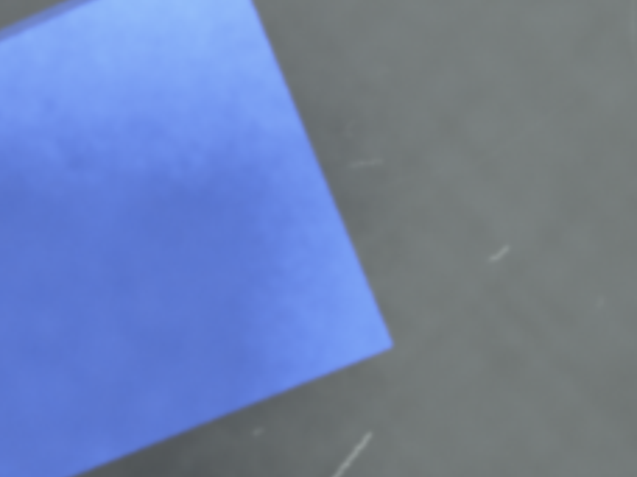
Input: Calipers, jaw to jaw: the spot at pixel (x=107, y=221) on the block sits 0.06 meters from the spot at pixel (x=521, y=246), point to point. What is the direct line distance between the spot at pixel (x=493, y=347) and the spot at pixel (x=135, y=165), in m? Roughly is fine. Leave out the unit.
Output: 0.06
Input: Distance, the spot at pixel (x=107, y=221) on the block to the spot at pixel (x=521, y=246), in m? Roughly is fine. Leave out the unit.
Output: 0.06
